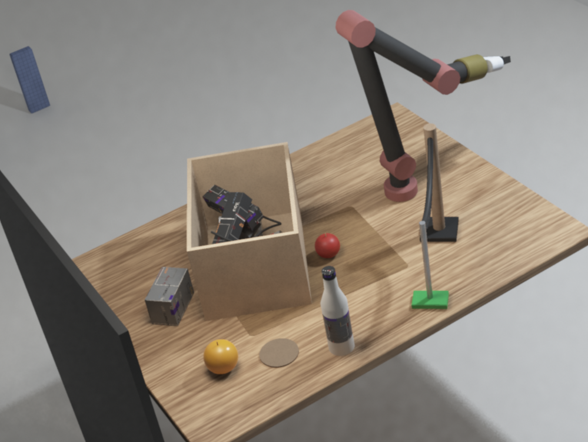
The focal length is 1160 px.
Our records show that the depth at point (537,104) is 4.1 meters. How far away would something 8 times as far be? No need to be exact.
32.8 meters.
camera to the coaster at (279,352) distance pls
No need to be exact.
2.4 meters.
